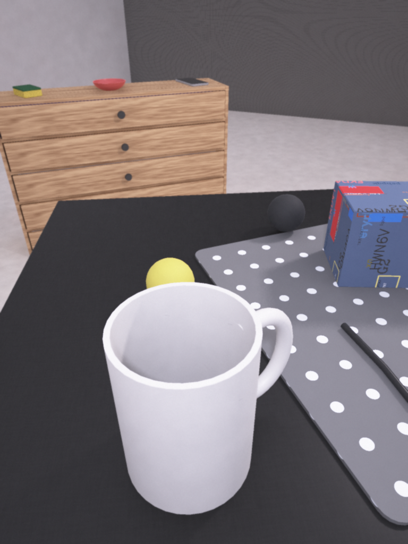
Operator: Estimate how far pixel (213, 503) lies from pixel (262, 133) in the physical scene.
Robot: 320.1 centimeters
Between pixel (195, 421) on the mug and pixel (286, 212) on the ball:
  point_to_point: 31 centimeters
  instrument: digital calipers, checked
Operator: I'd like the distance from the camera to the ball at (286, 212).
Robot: 43.8 centimeters
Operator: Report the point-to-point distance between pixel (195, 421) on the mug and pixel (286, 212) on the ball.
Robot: 31 centimeters
